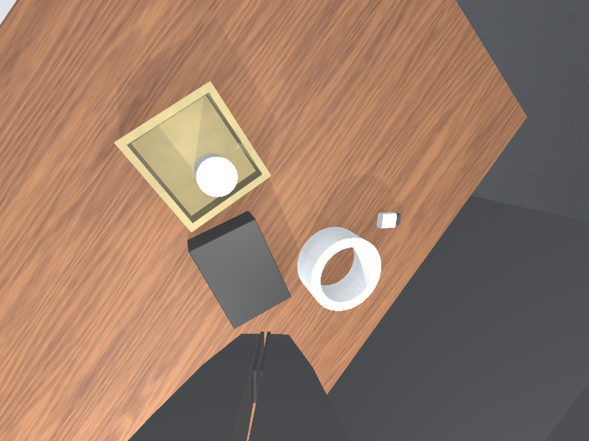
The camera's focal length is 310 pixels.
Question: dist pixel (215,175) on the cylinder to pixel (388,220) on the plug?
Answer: 25.2 cm

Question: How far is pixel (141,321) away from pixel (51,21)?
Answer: 30.6 cm

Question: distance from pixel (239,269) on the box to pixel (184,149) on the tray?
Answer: 14.2 cm

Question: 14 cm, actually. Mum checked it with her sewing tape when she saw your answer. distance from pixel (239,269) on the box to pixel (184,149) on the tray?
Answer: 14 cm

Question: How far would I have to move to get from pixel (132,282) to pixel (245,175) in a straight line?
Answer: 17.4 cm

